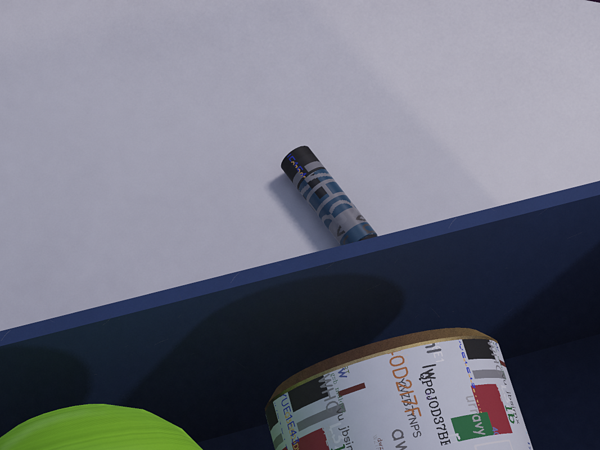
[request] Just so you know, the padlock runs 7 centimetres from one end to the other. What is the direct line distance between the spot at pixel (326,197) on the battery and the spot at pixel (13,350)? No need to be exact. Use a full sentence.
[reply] The segment joining the spot at pixel (326,197) on the battery and the spot at pixel (13,350) has a length of 18 centimetres.
